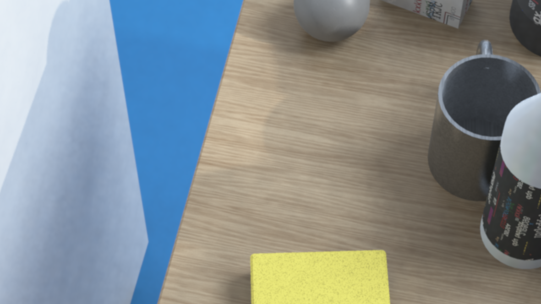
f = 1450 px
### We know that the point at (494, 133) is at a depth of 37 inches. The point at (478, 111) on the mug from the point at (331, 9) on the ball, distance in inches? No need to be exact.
5 inches

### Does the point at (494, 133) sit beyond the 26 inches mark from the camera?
yes

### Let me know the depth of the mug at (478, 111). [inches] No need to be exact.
37 inches

